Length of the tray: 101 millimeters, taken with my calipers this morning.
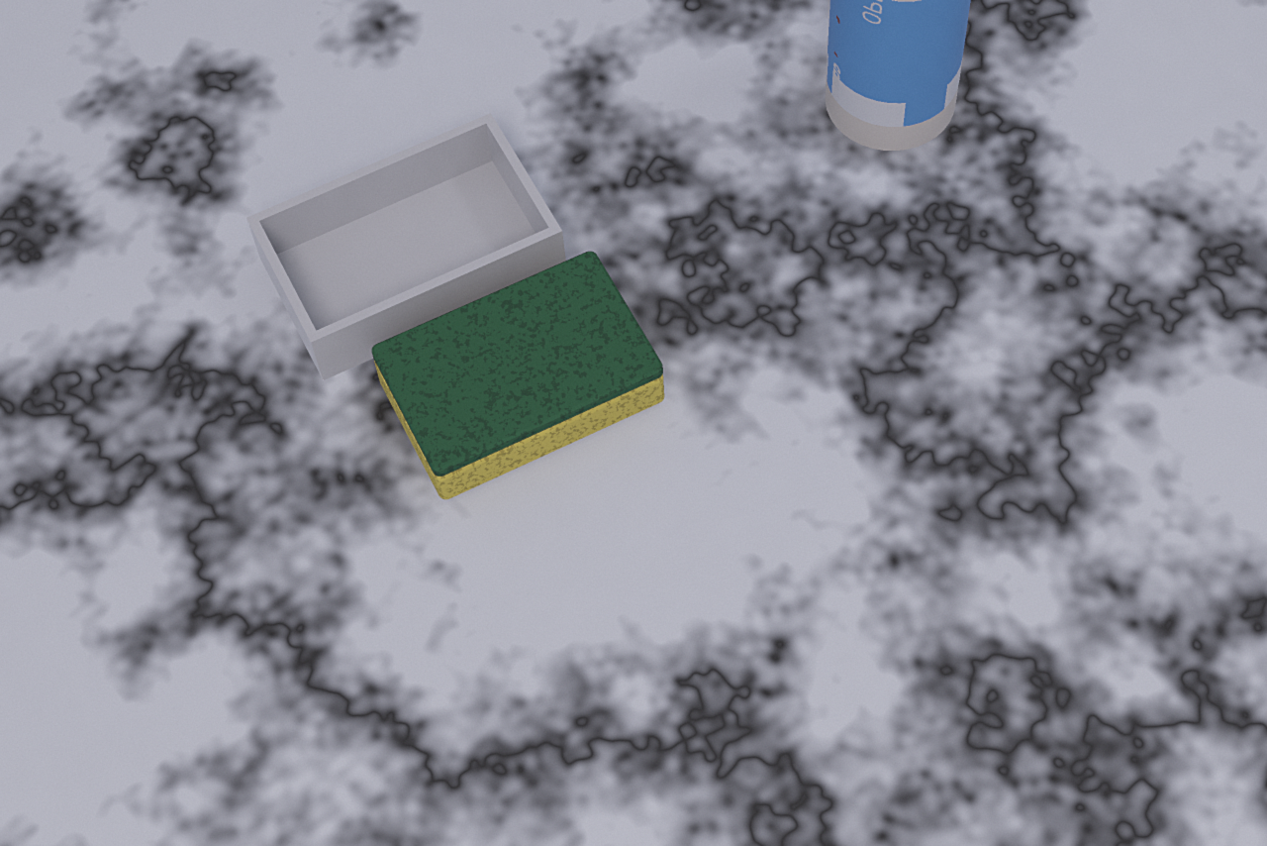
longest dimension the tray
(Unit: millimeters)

101

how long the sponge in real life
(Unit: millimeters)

90

